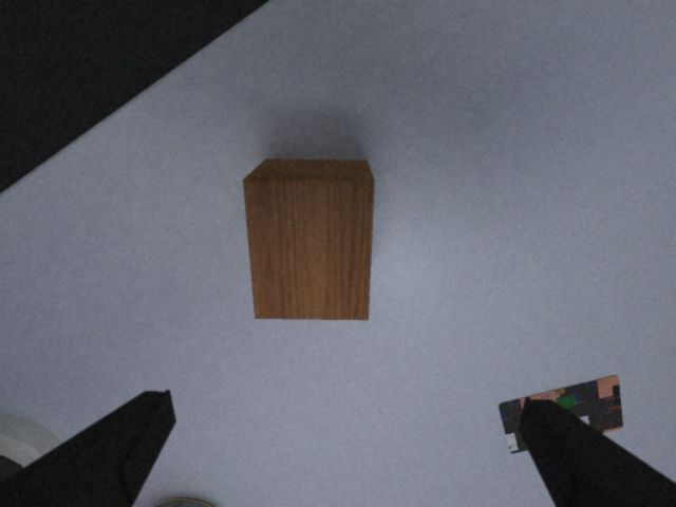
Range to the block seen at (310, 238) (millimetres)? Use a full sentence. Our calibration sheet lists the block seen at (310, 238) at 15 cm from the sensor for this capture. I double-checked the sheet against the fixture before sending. The block seen at (310, 238) has a depth from the camera of 150 mm.
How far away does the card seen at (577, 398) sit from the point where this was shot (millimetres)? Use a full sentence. The z-distance from the camera to the card seen at (577, 398) is 237 mm.
